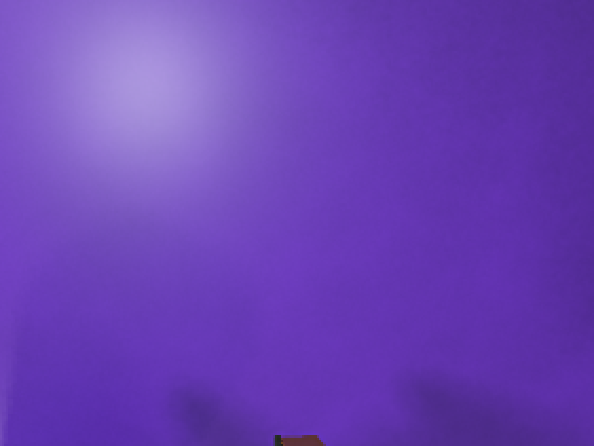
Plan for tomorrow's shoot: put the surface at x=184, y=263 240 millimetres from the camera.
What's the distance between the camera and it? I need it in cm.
22.2 centimetres
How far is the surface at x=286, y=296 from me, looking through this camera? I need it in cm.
23.3 centimetres
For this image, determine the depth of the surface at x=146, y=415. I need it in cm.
24.2 centimetres
